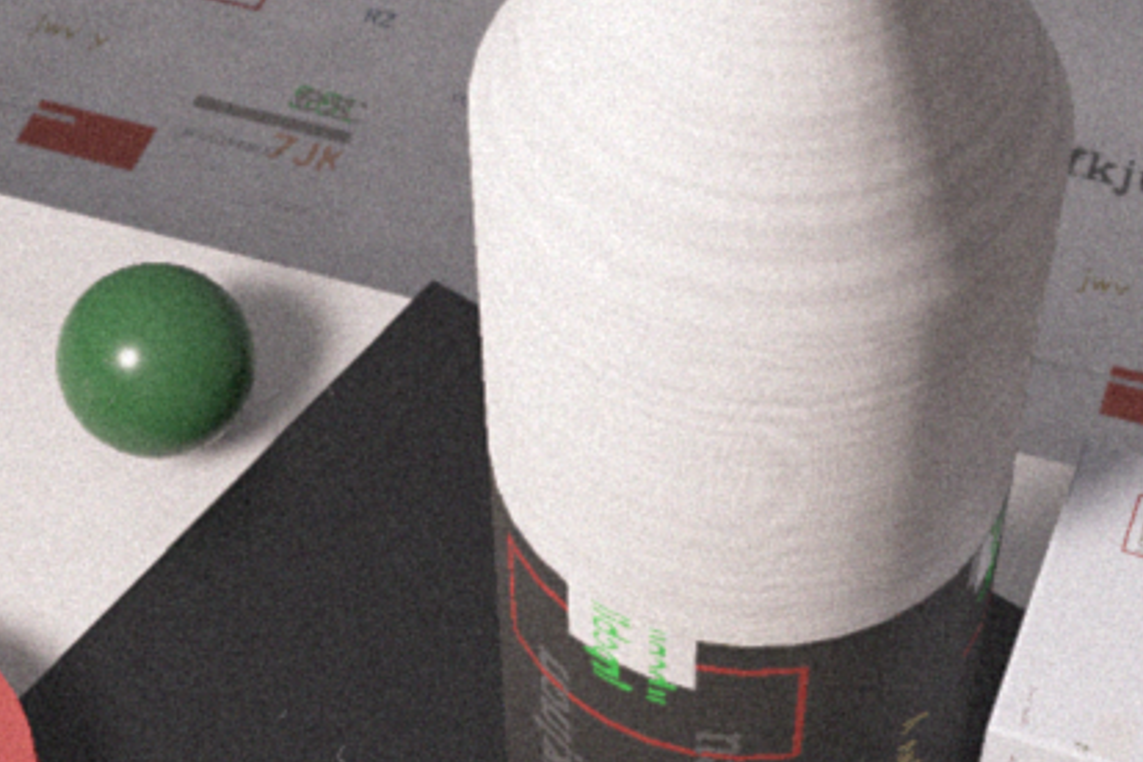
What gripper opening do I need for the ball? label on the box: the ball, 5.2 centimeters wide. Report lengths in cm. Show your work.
Real span = 5.2 cm (your figure)
No estimate is needed, so the answer is 5.2 cm.
